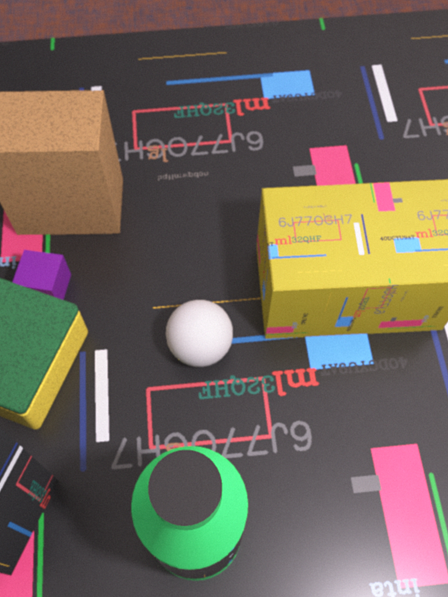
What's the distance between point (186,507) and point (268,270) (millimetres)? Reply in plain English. The 3D distance between point (186,507) and point (268,270) comes to 174 mm.
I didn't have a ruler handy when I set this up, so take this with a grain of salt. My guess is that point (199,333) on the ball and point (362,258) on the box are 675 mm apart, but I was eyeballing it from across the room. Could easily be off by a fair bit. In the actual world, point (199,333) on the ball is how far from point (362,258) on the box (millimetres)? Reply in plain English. Going straight from point (199,333) on the ball to point (362,258) on the box covers 107 mm.
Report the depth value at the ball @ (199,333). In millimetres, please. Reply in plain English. The z-distance from the camera to the ball @ (199,333) is 402 mm.
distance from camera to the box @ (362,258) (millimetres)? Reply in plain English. In camera coordinates, the box @ (362,258) has a depth of 389 mm.
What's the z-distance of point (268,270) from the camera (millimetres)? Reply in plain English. Relative to the camera, point (268,270) sits at a depth of 399 mm.
